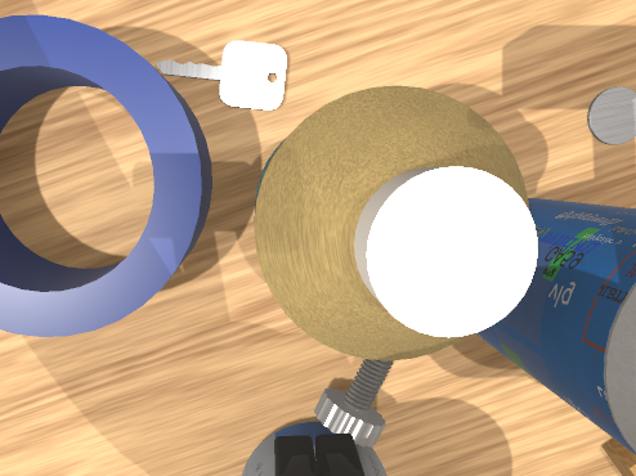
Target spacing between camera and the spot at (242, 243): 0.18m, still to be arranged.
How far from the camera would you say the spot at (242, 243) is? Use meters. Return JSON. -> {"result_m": 0.249}
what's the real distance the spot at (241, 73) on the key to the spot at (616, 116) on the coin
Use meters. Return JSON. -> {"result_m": 0.158}
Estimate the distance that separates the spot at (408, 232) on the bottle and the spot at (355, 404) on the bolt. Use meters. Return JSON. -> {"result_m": 0.157}
